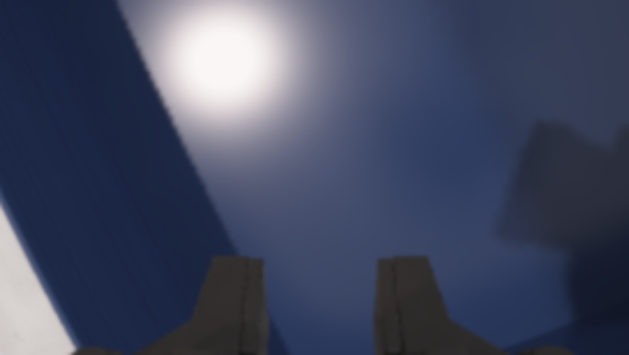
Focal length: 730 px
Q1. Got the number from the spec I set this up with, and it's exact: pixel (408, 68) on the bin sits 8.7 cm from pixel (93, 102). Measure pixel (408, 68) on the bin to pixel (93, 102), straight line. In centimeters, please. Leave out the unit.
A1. 8.7

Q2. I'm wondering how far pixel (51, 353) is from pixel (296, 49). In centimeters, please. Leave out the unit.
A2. 13

